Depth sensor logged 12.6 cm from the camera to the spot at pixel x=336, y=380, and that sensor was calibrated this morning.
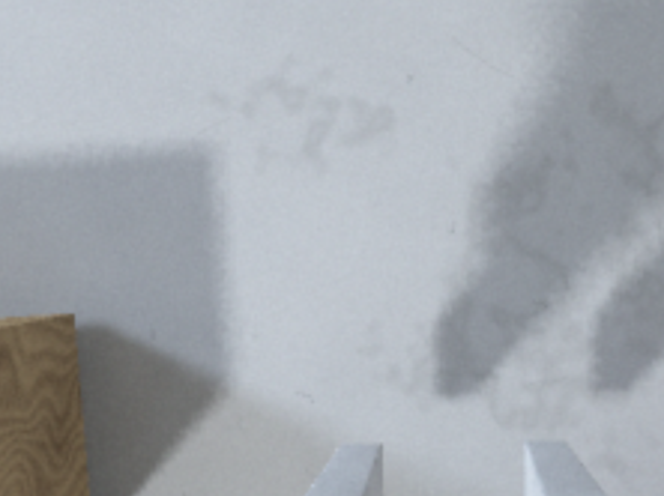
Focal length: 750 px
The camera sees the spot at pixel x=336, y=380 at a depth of 12.6 cm.
